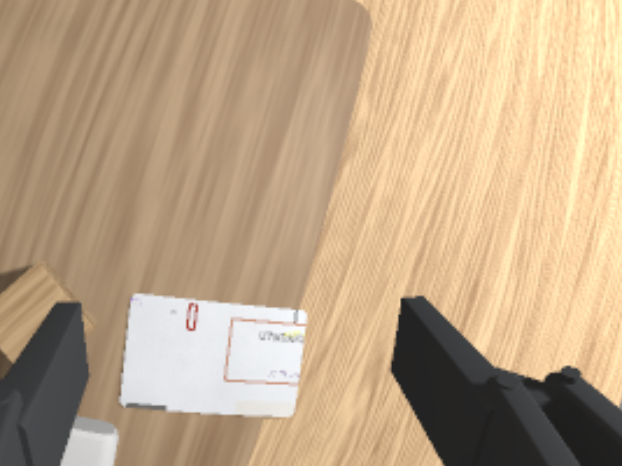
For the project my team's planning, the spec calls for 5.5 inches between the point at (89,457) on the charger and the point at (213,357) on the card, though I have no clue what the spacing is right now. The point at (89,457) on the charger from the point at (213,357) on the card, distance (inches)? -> 2.9 inches
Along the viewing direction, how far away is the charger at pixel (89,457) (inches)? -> 7.9 inches
